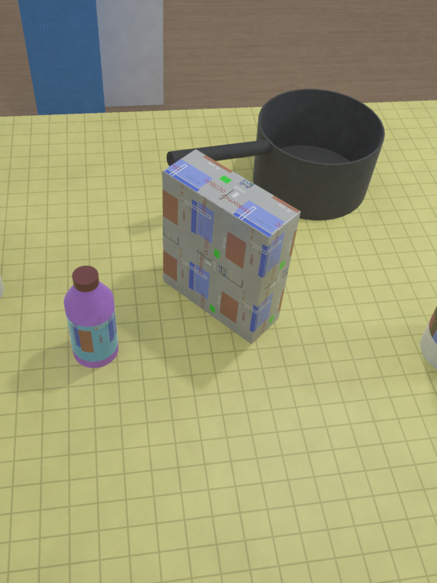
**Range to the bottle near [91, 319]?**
773 mm

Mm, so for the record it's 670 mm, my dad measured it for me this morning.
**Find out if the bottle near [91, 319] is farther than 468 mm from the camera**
yep

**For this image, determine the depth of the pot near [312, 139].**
1011 mm

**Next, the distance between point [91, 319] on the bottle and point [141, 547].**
226 mm

